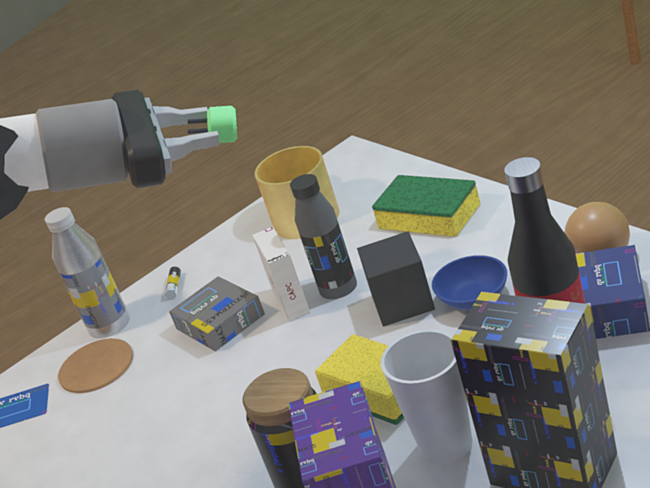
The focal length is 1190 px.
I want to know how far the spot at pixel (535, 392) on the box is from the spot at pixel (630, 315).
Taking depth into account, the spot at pixel (535, 392) on the box and the spot at pixel (630, 315) are 23.9 cm apart.
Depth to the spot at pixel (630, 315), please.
In camera coordinates, the spot at pixel (630, 315) has a depth of 112.9 cm.
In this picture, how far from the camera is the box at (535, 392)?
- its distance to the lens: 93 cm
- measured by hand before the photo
The box at (535, 392) sits 93 cm from the camera.
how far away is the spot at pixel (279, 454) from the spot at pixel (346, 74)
The Euclidean distance from the spot at pixel (346, 74) to the spot at pixel (279, 454) measures 243 cm.
